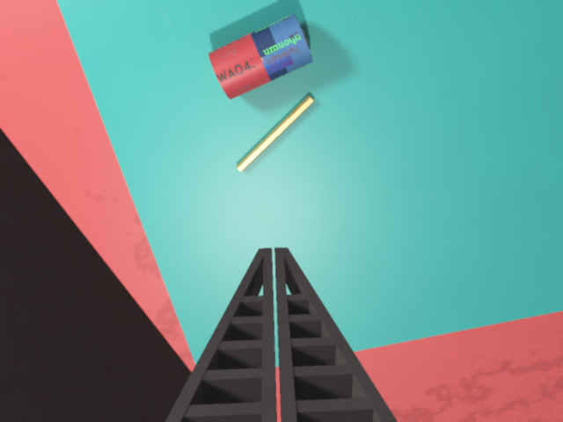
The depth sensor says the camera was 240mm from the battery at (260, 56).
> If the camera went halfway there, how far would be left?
120mm
